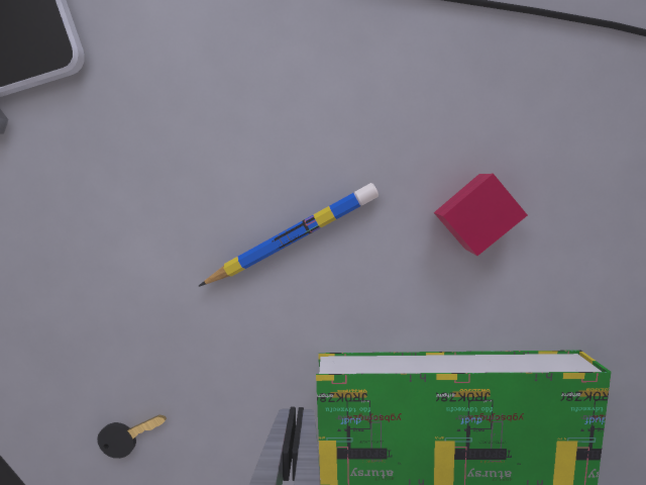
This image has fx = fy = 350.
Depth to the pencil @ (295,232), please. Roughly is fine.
21 cm
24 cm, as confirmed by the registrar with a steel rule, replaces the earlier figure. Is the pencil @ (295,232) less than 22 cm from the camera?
no
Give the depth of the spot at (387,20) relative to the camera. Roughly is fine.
22 cm
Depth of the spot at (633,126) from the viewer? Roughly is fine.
23 cm
